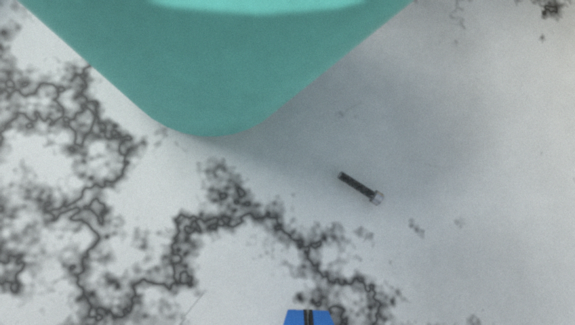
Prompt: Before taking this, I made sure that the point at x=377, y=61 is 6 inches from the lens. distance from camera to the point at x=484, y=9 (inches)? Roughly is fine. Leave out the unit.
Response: 7

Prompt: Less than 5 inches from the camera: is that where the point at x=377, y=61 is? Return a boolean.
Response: false

